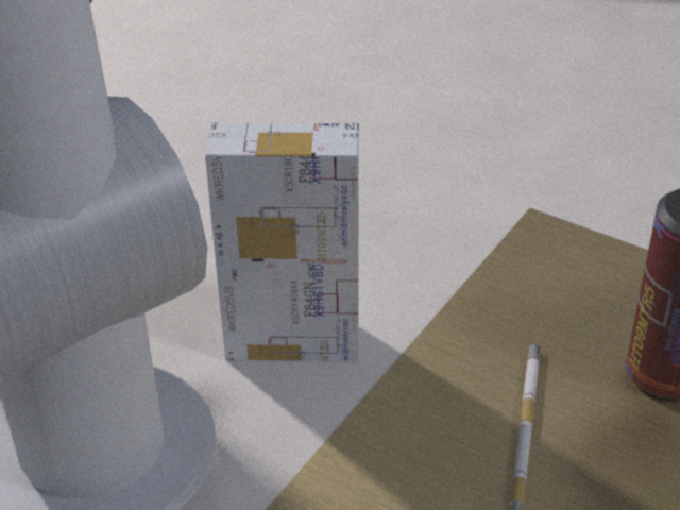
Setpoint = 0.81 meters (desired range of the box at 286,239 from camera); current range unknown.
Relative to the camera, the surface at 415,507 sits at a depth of 0.68 meters.
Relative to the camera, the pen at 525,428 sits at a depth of 0.72 meters.
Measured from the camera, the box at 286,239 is 0.71 meters away.
